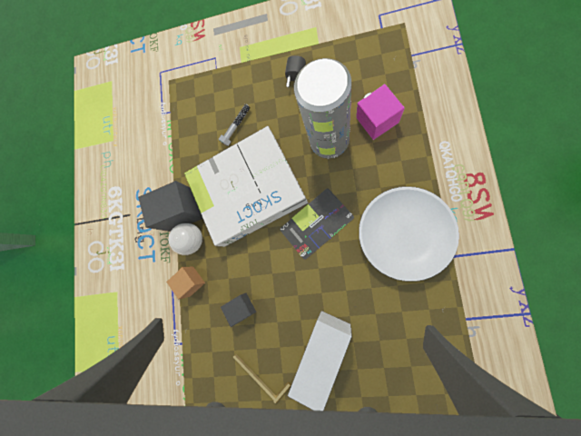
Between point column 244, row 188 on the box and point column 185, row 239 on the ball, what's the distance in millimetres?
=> 100 millimeters
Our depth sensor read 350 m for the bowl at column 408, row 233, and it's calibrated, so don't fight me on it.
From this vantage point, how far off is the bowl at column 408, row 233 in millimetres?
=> Roughly 352 millimeters. The 350 m figure must have the wrong number or unit.
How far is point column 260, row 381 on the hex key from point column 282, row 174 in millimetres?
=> 263 millimeters
